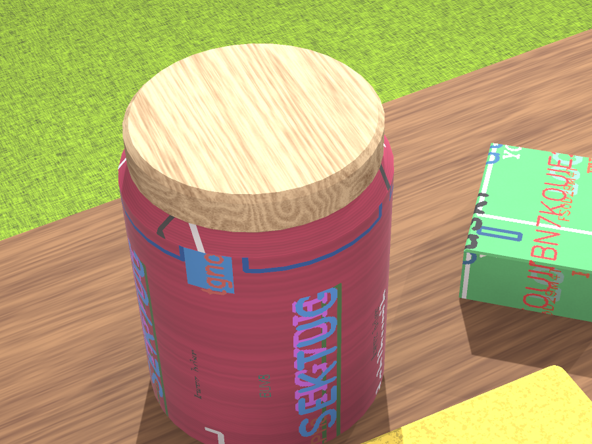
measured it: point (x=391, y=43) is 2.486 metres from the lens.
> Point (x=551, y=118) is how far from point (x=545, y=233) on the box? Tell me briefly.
Straight line: 0.133 metres.
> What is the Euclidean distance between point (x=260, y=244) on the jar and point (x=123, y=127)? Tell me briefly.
Straight line: 0.067 metres.
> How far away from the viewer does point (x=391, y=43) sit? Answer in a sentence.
No need to estimate: it's 2.486 metres.
